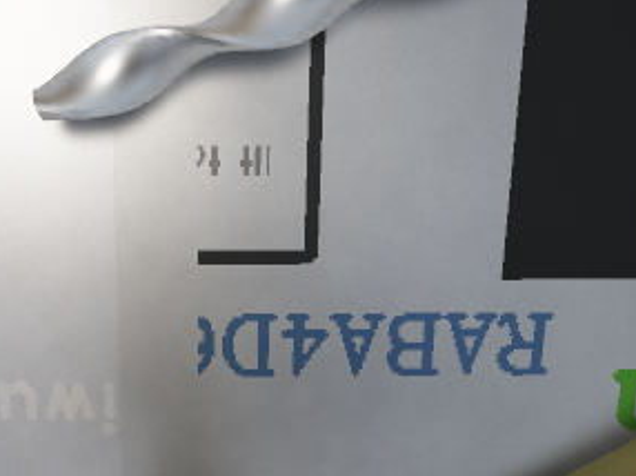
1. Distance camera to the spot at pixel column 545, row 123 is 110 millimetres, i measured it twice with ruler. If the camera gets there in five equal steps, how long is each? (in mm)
22 millimetres
